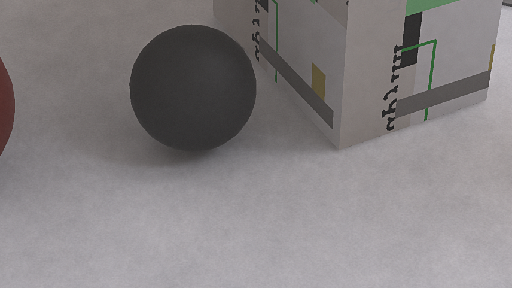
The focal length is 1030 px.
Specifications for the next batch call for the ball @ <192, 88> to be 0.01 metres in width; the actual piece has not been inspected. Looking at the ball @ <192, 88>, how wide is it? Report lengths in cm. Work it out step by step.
Distance ≈ 34.0 cm
Edges: (130, 88), (256, 88)
Apparent span = 256 - 130 = 126 px
Physical span = distance * apparent span / focal length = 34.0 * 126 / 1030 = 4.2 cm
